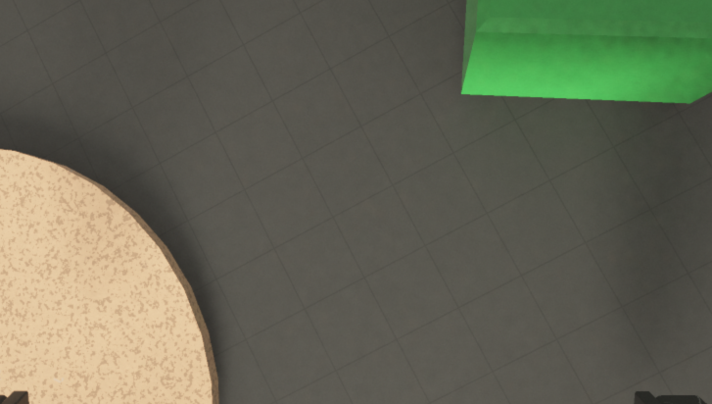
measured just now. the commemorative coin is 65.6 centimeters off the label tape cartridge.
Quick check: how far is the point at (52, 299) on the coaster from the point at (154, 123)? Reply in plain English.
Straight line: 3.7 centimeters.
